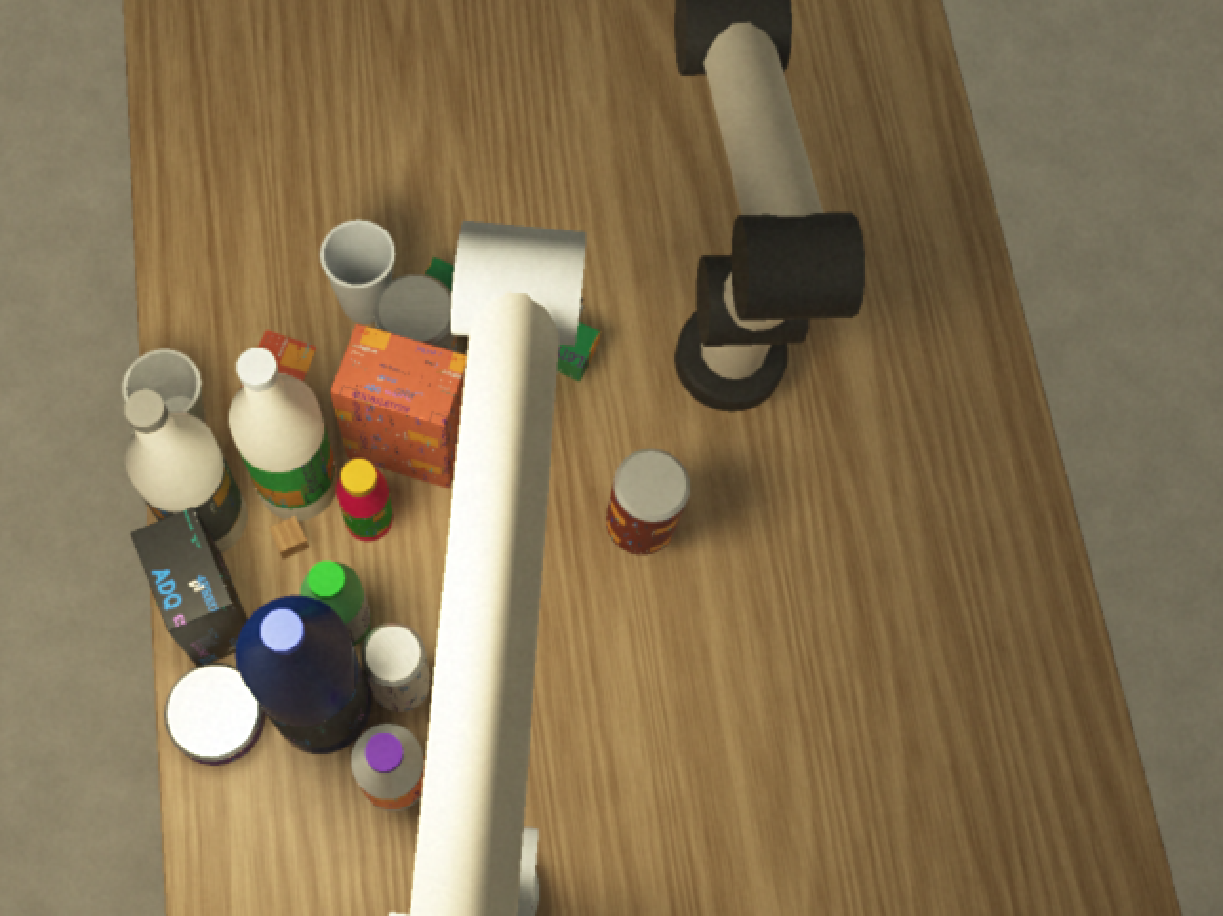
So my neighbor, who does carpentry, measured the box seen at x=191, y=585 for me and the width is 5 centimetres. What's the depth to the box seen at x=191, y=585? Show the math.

True span = 5.0 cm (from the question)
Endpoints: (158, 603), (228, 573)
Apparent span = √((228 - 158)² + (603 - 573)²) = 76 px
Focal length ≈ 1660 px
Distance from the camera = focal length · true span / apparent span = 1660 · 5.0 / 76 = 109.2 cm
